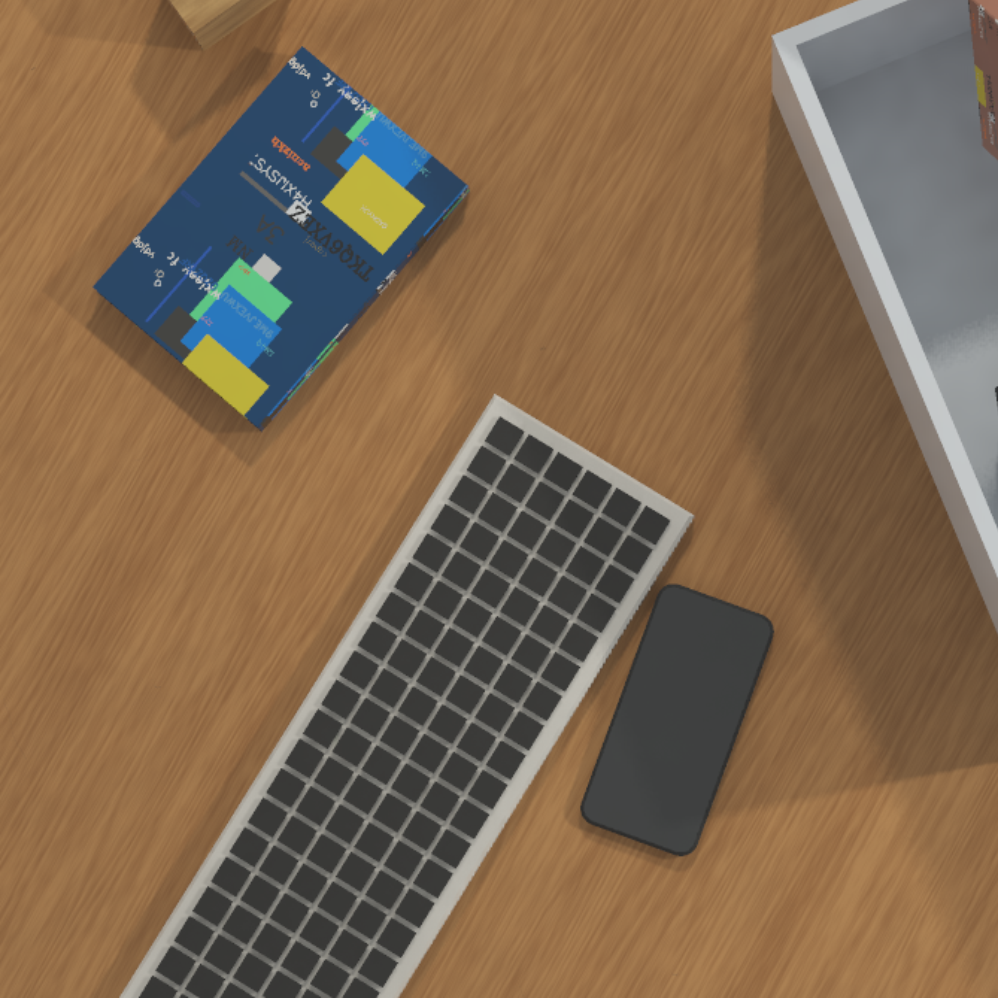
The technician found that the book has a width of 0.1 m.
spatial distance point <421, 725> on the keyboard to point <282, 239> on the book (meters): 0.23
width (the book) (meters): 0.1
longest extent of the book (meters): 0.14
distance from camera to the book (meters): 2.36
